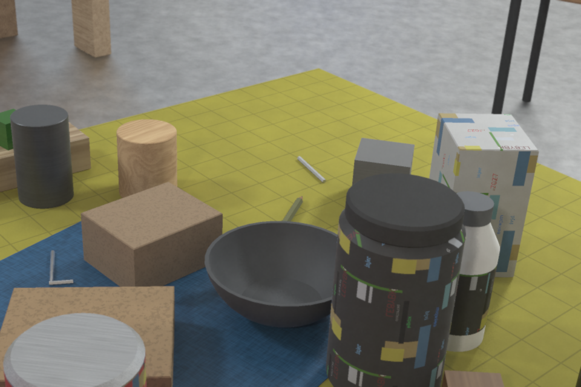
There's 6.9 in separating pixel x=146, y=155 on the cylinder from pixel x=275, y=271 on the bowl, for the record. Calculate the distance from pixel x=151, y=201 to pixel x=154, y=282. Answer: 3 in
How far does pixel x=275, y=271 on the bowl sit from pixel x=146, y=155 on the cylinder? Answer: It's 6.9 in, as stated.
